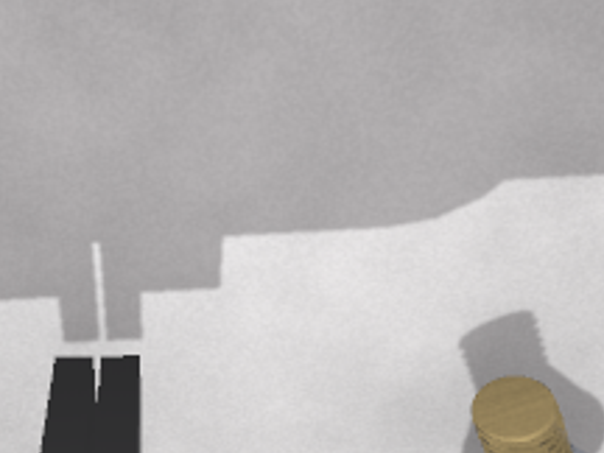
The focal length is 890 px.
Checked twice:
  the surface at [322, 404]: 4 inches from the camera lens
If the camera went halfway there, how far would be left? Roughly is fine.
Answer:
2 inches
